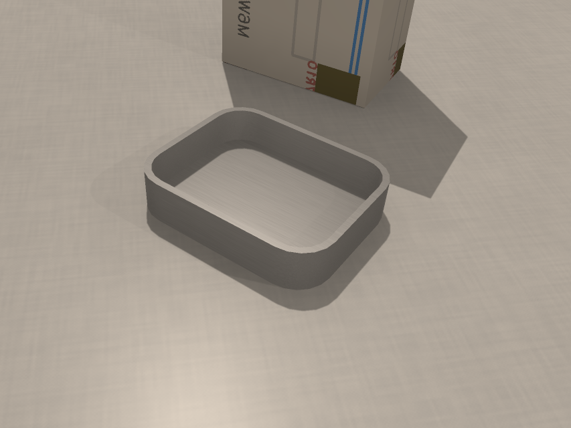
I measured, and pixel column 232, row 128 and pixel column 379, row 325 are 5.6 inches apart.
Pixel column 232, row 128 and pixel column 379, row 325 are 5.6 inches apart.
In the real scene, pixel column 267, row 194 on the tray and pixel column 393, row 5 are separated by 5.6 inches, point to point.
